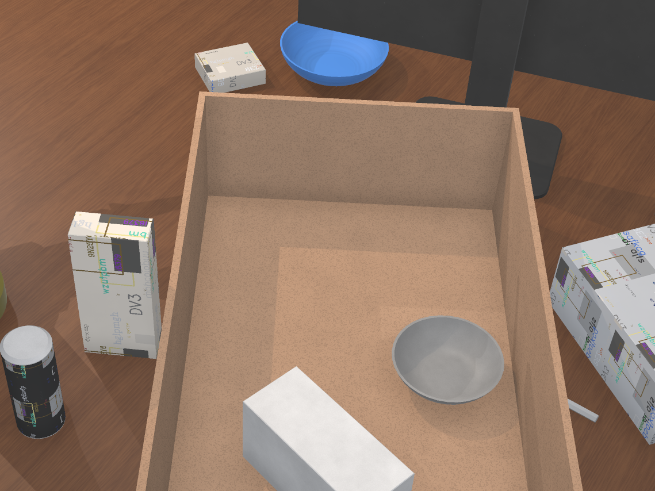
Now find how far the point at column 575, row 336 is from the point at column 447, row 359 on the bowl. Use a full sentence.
The point at column 447, row 359 on the bowl and the point at column 575, row 336 are 0.165 meters apart.
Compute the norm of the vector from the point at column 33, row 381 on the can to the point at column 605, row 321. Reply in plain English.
Straight-line distance, the point at column 33, row 381 on the can to the point at column 605, row 321: 0.639 meters.
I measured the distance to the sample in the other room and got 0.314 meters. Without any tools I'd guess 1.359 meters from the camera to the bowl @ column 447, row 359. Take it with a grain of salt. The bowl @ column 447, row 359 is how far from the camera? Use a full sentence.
The camera sees the bowl @ column 447, row 359 at a depth of 1.349 meters.
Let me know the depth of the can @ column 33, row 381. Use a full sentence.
The camera sees the can @ column 33, row 381 at a depth of 1.173 meters.
